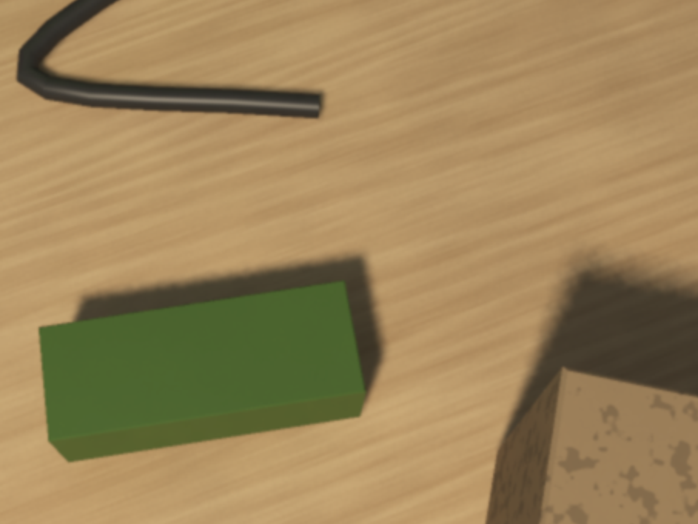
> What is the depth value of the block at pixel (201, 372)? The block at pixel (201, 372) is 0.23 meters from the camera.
0.23 meters
